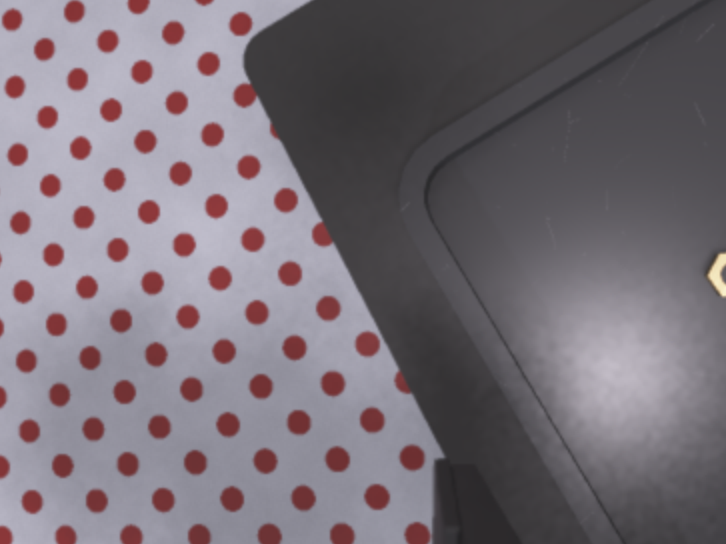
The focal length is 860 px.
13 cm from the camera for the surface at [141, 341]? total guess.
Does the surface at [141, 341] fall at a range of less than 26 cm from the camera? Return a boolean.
False
